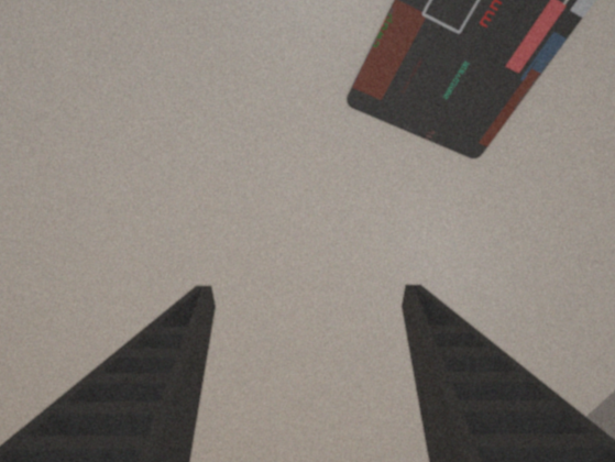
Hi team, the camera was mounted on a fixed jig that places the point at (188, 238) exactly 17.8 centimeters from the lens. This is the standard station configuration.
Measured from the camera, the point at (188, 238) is 17.8 centimeters away.
